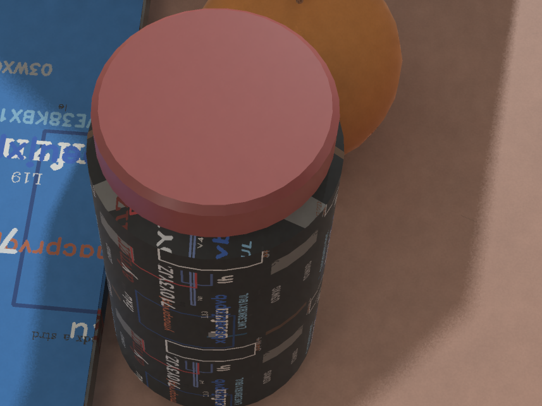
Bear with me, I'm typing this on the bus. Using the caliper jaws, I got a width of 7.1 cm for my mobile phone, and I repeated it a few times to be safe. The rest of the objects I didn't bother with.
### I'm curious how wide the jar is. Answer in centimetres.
6.6

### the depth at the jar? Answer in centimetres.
31

